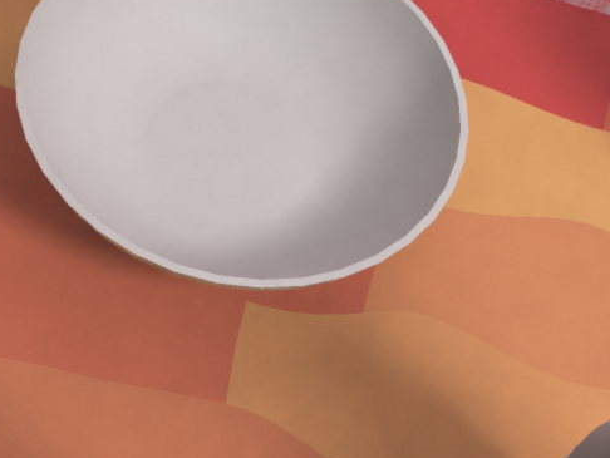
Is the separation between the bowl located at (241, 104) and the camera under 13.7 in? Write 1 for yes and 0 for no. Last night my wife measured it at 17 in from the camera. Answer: 0
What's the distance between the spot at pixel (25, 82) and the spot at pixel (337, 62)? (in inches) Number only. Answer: 4.5
